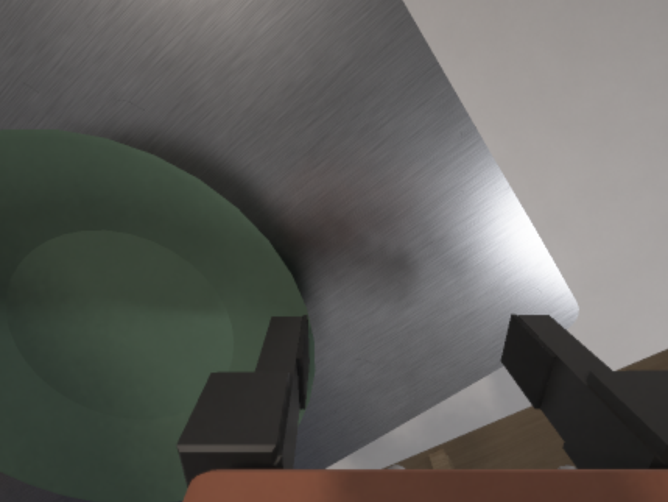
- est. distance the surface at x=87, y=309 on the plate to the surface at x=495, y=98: 20.7 cm.
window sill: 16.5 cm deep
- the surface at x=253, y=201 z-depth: 14.6 cm.
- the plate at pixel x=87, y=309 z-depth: 15.6 cm.
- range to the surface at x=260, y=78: 13.1 cm.
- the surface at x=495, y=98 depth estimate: 13.9 cm.
